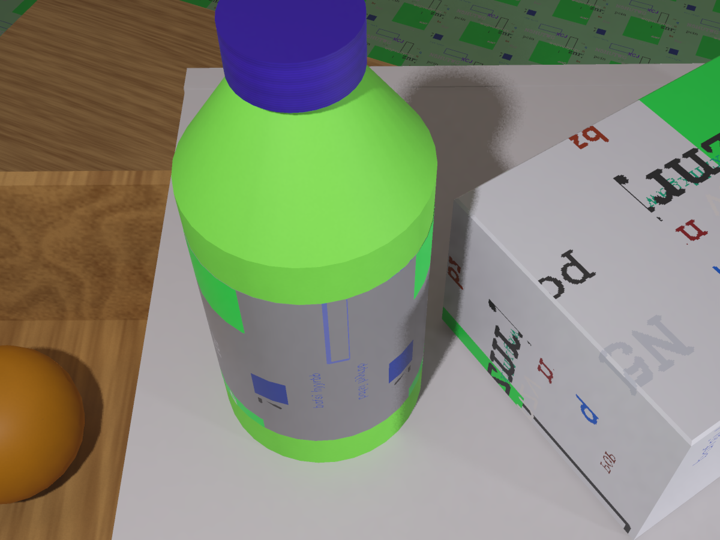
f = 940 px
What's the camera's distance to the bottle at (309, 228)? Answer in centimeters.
20 centimetres.

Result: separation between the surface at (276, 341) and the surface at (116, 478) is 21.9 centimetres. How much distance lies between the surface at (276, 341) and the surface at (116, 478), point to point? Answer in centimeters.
21.9 centimetres.

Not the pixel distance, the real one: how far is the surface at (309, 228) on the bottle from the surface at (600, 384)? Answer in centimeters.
8.3 centimetres.

